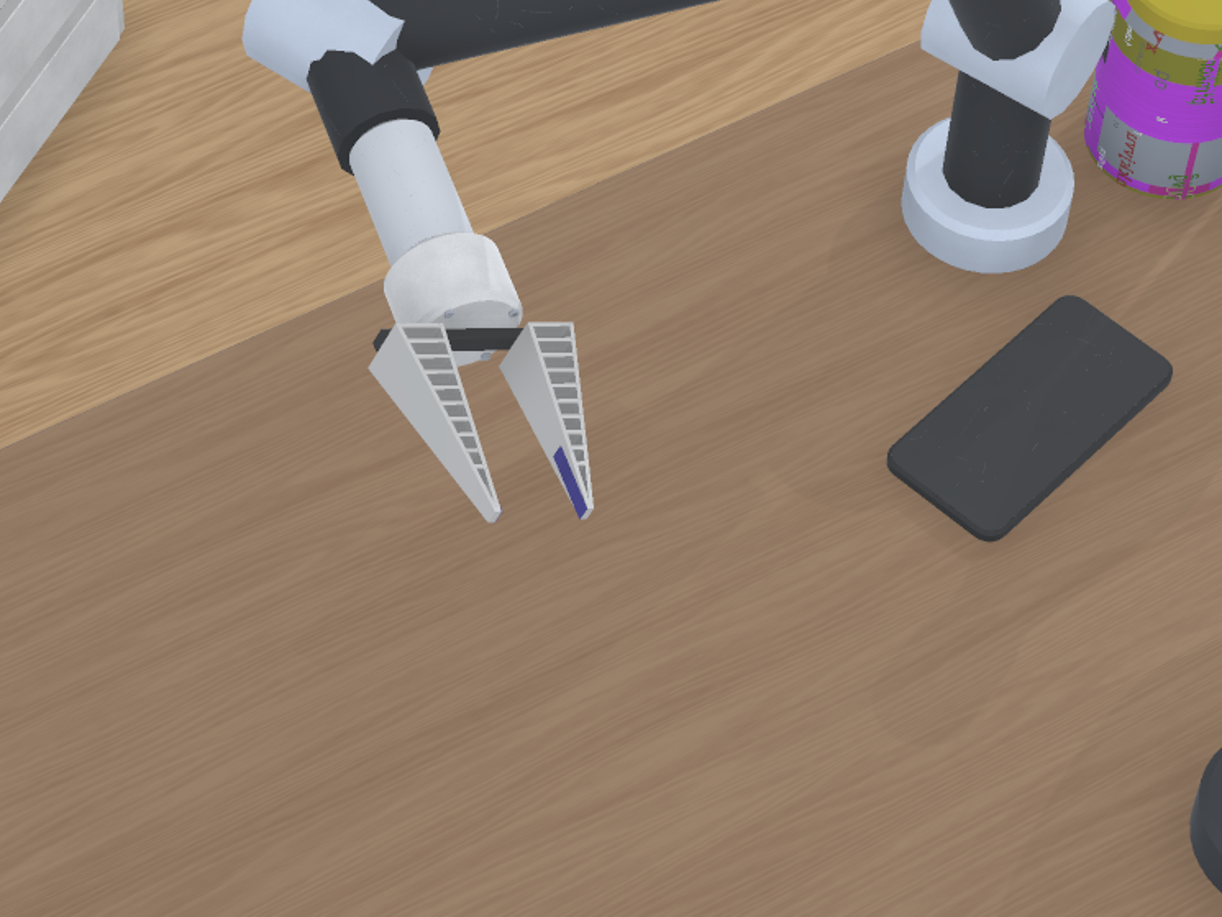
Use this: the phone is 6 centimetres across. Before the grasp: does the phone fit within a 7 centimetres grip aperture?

Yes

